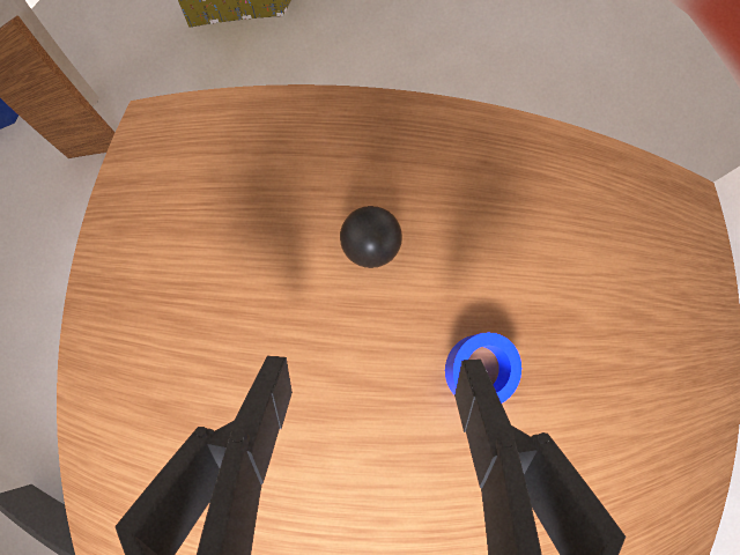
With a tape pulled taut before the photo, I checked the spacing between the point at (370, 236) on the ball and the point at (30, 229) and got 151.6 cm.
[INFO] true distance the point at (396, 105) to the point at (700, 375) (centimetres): 35.3
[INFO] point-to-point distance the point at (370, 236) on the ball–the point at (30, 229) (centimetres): 151.6
